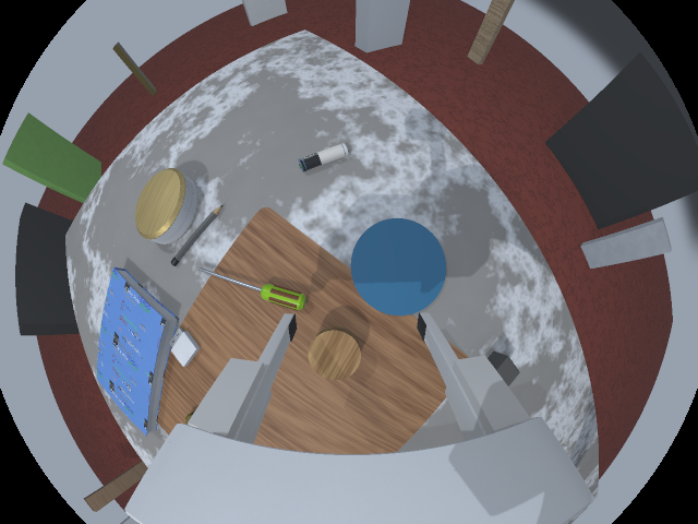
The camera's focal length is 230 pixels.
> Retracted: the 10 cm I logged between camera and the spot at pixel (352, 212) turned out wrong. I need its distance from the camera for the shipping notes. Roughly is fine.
around 22 cm
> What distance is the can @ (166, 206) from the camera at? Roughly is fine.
around 18 cm
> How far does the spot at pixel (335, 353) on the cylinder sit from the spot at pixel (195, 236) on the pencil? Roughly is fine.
around 18 cm
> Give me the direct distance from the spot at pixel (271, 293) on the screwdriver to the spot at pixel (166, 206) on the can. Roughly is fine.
around 15 cm
